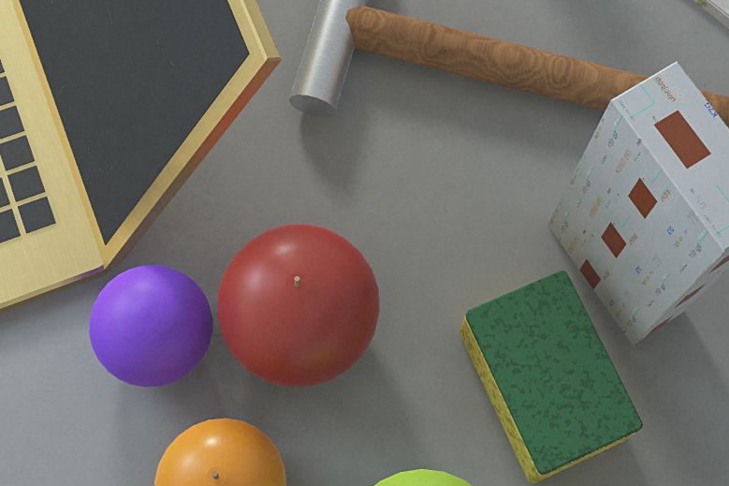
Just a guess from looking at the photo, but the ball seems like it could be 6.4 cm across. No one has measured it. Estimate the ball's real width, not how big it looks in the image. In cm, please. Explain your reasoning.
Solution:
Distance from the camera ≈ 61.9 cm
Edge pixels: (89, 325), (211, 325)
Apparent size = 211 − 89 = 122 px
Focal length ≈ 1260 px
Real size = distance from the camera × apparent size / focal length = 61.9 × 122 / 1260 = 6.0 cm
